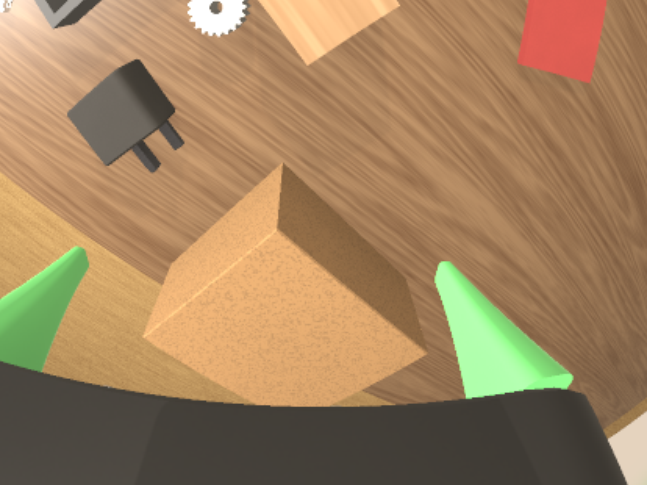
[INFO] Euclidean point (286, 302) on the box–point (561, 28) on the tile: 21.5 cm
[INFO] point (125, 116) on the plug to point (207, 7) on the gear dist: 6.6 cm
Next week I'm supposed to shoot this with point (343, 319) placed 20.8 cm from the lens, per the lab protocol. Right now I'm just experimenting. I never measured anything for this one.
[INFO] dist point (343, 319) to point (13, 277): 189.8 cm
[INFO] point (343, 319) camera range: 20.2 cm
